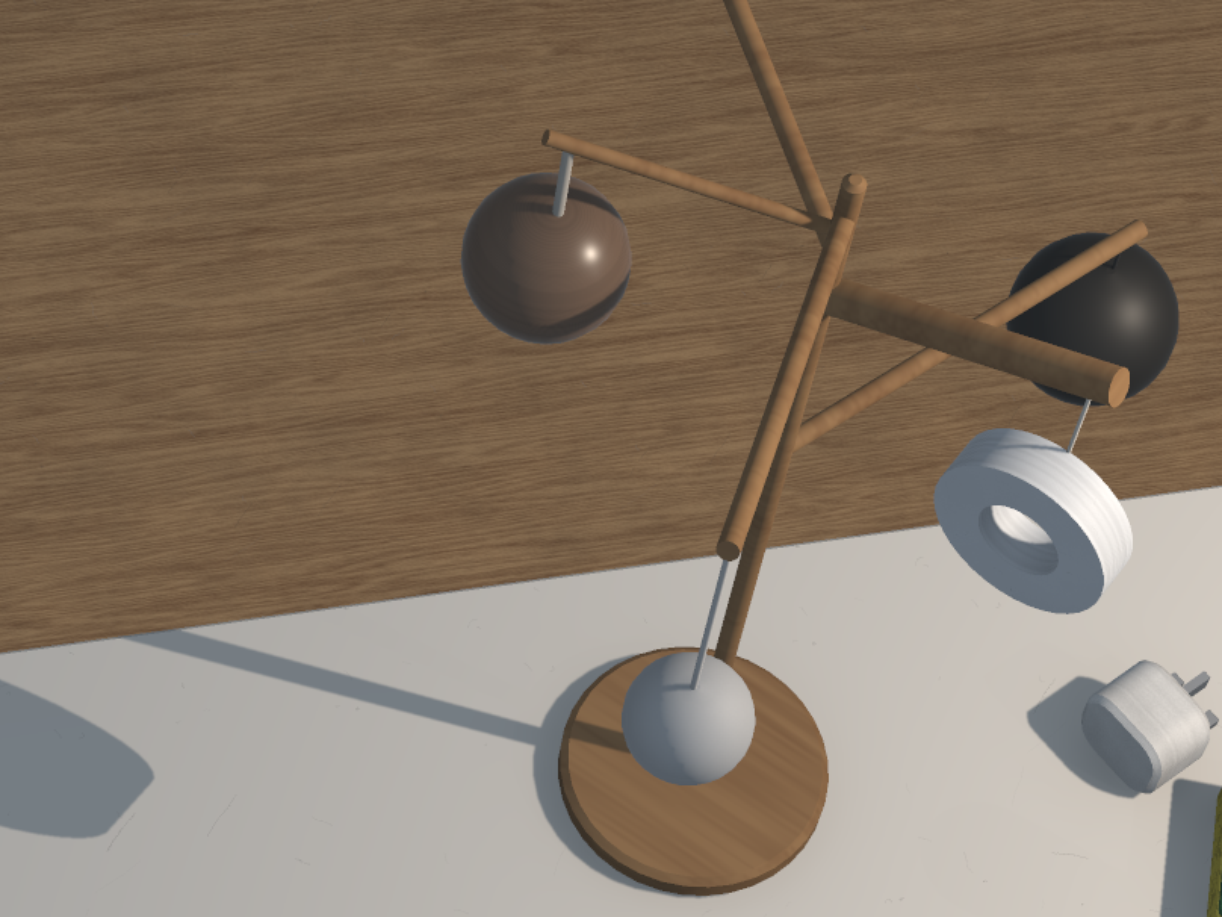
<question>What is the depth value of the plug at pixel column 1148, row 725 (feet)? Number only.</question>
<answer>5.6</answer>
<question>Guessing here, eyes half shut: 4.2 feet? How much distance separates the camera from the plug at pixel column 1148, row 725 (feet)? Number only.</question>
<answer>5.6</answer>
